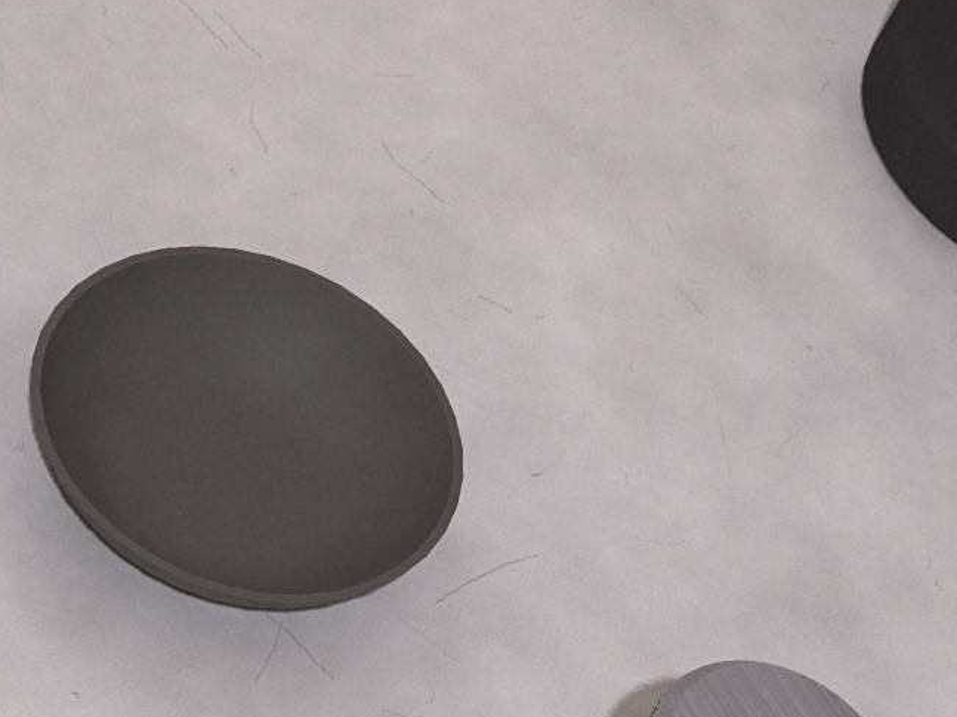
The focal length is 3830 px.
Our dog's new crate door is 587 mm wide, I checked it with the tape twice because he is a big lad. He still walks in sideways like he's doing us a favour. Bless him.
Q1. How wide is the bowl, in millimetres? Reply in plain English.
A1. The width across the bowl works out to 126 mm.

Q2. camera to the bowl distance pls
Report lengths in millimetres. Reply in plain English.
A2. Along the camera's viewing axis, the bowl is 1114 mm out.

